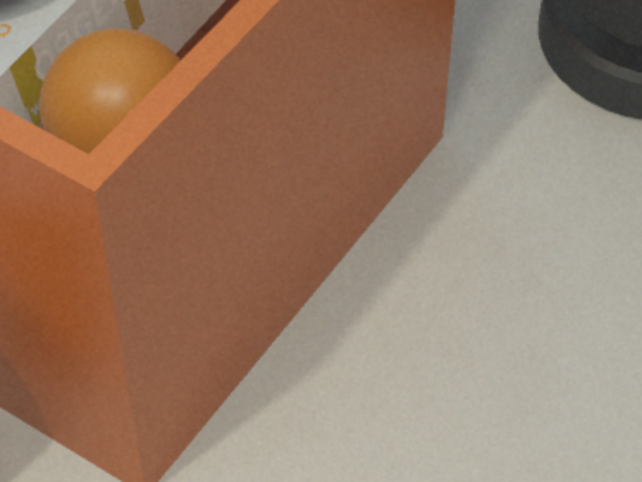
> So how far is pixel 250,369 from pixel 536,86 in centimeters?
23.8
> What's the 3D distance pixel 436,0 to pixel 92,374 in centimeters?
24.3
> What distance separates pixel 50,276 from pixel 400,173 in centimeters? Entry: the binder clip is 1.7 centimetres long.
25.5
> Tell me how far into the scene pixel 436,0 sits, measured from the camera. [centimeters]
80.3
